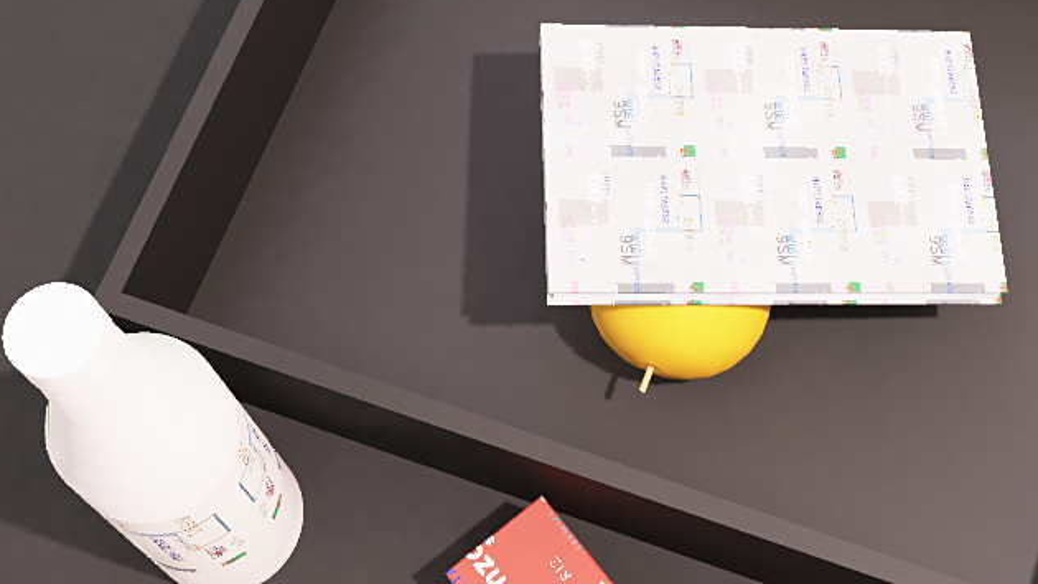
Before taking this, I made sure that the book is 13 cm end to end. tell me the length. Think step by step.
Actual size ≈ 13.0 cm, as given
No estimate is needed, so the answer is 13.0 cm.
